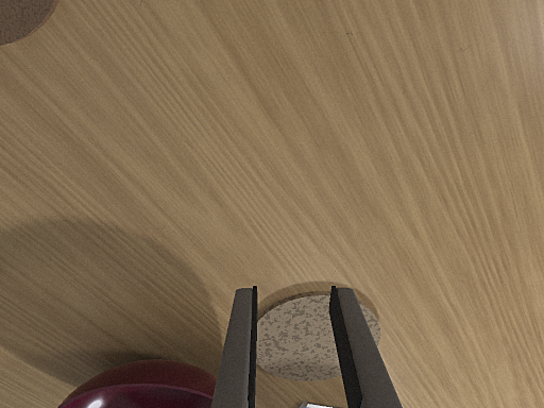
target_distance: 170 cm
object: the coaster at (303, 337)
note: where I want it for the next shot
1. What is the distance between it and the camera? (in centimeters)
24.4
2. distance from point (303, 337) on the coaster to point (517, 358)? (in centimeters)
18
